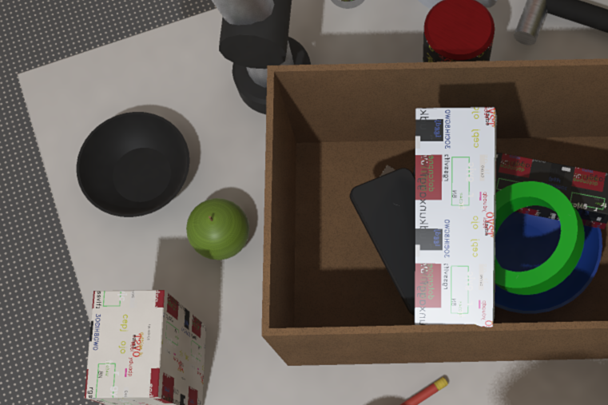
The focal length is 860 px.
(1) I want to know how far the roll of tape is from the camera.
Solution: 31.5 inches.
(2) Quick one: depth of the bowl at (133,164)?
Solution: 38.1 inches.
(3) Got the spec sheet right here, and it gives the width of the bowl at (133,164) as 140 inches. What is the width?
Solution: Roughly 4.8 inches. The 140 inches figure must have the wrong number or unit.
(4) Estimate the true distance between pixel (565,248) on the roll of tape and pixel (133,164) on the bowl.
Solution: 19.5 inches.
